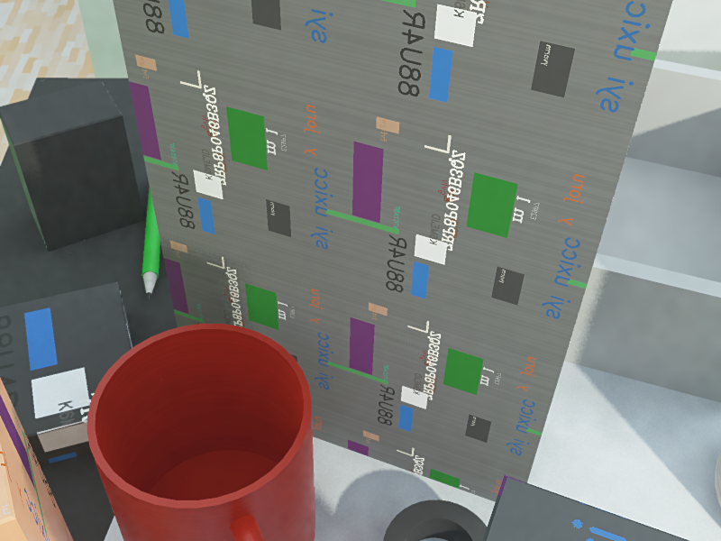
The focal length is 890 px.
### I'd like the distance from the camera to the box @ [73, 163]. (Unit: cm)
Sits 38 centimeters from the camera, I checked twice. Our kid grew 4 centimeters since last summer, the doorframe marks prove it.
38 cm

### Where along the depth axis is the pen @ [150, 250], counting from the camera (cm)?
39.7 cm

